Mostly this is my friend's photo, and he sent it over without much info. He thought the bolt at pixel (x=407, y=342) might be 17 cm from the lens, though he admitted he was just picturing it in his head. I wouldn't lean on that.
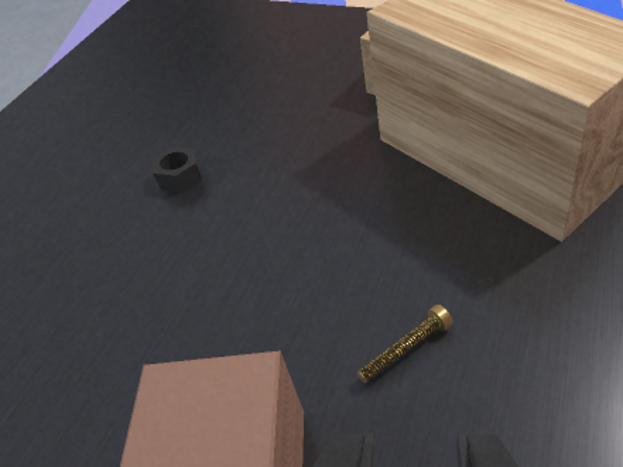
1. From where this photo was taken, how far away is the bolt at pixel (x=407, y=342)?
The camera is 20.8 cm from the bolt at pixel (x=407, y=342).
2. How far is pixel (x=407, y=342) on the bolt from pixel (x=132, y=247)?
I get 13.1 cm.
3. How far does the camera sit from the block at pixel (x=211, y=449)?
The block at pixel (x=211, y=449) sits about 15.9 cm away.
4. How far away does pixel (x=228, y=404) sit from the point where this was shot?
It's roughly 16.7 cm from the lens.
